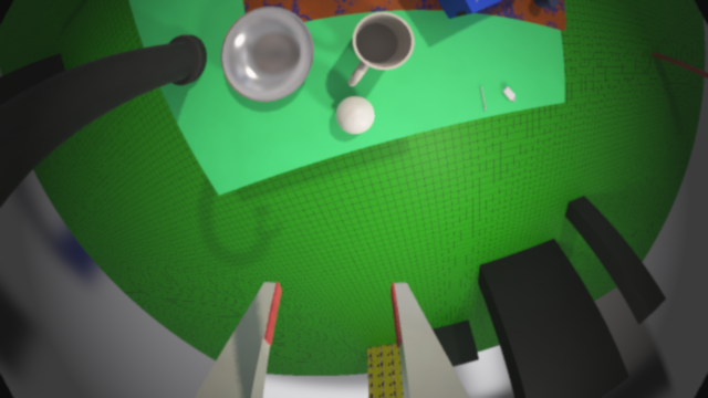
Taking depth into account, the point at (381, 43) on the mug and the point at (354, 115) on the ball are 12 centimetres apart.
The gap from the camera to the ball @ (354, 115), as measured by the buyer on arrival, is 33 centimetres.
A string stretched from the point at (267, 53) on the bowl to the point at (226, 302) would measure 263.7 centimetres.
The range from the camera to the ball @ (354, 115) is 33 centimetres.
